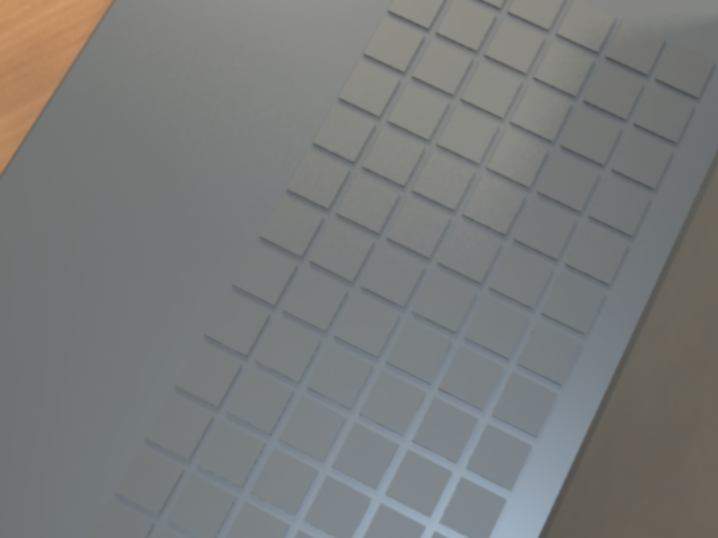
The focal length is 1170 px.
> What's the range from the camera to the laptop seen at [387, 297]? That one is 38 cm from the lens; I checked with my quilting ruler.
38 cm
